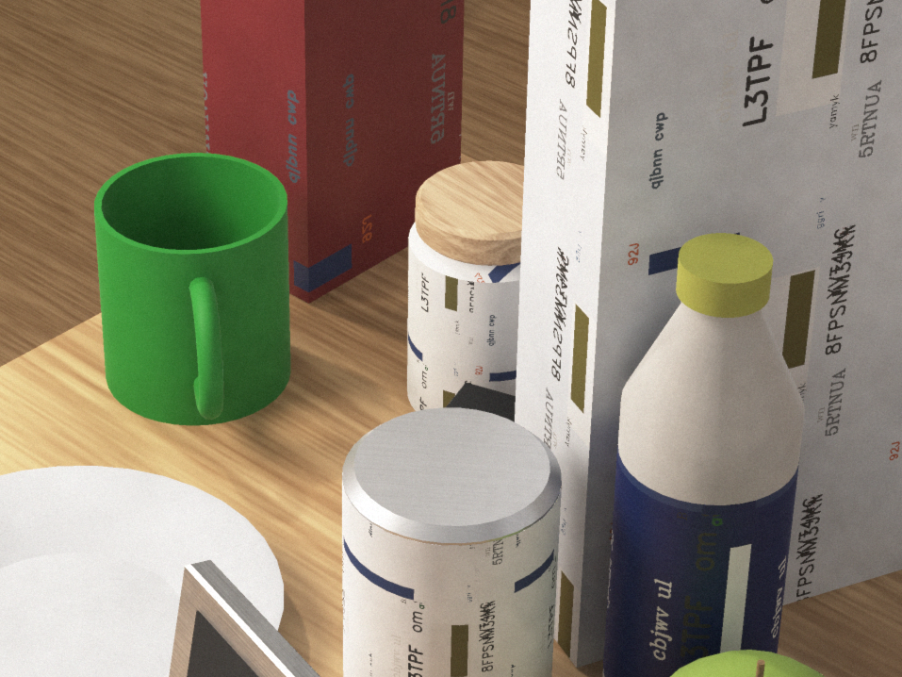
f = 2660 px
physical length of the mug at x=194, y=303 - 115 millimeters
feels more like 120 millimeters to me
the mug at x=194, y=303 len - 115 millimeters
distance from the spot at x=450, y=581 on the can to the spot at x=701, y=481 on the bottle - 89 millimeters
